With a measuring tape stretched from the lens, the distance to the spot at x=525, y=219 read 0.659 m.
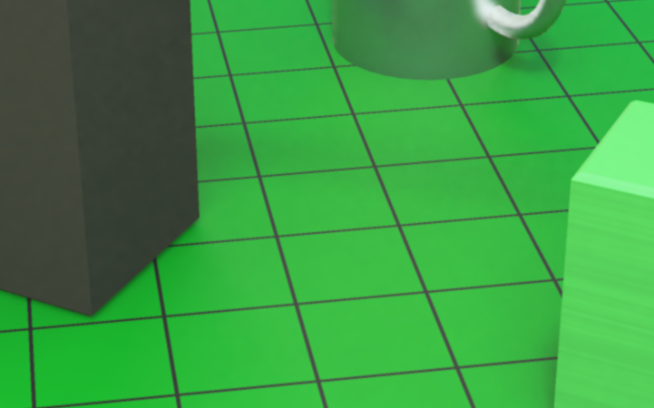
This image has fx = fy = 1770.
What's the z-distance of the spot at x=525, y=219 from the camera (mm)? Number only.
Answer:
659
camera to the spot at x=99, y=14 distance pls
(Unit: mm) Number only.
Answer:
560
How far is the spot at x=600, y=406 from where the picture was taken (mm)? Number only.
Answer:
534
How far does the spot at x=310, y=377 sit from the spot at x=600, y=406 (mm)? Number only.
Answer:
95
